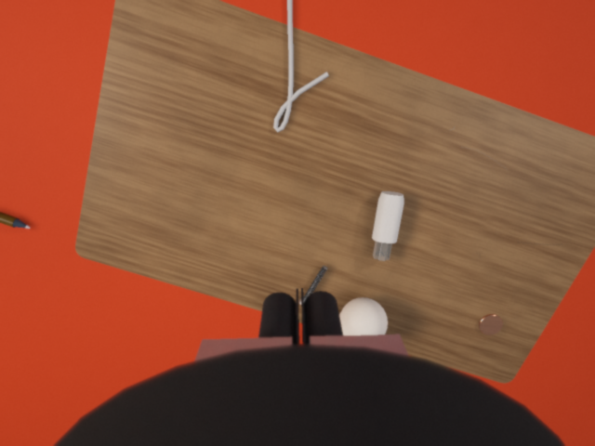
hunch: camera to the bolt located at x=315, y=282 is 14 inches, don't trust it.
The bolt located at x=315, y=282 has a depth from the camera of 12 inches.
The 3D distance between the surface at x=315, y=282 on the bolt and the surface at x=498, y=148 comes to 7 inches.
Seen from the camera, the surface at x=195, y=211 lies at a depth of 12 inches.
